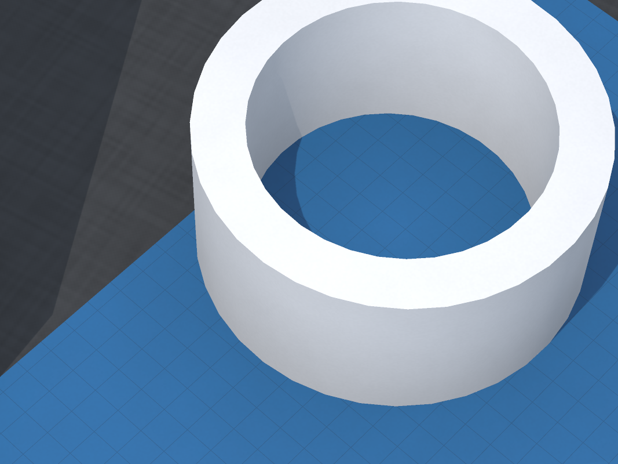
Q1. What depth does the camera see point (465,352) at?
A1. 469 mm

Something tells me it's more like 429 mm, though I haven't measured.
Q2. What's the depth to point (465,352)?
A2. 469 mm

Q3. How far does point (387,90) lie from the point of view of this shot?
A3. 526 mm

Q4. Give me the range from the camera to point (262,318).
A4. 476 mm

